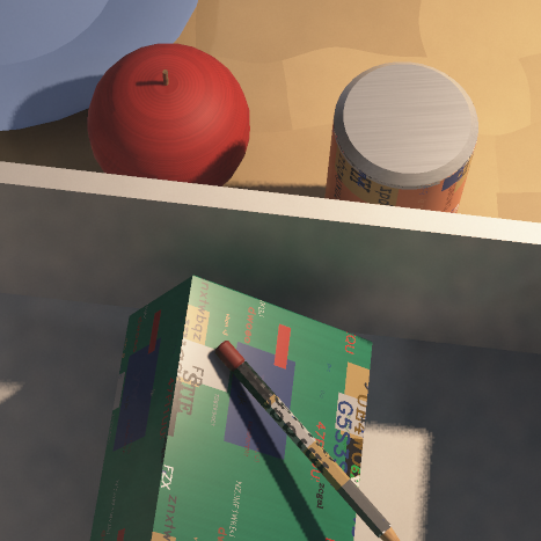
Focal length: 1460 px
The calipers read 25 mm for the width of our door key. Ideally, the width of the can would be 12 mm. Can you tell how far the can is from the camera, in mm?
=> 652
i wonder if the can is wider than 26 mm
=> Yes
